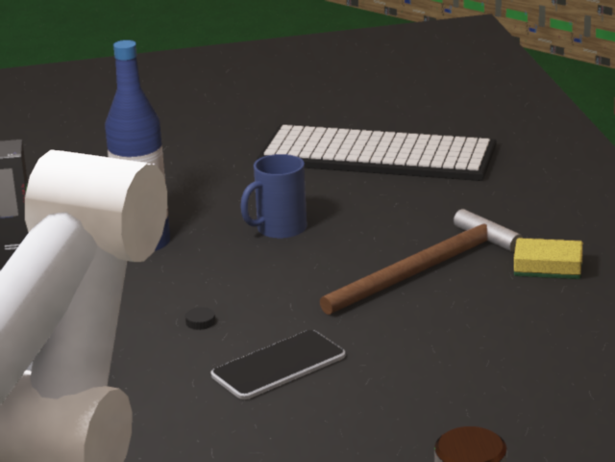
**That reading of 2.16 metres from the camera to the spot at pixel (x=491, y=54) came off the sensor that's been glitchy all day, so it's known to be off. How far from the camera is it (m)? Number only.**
2.95

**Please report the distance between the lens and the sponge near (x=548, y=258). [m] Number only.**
2.19

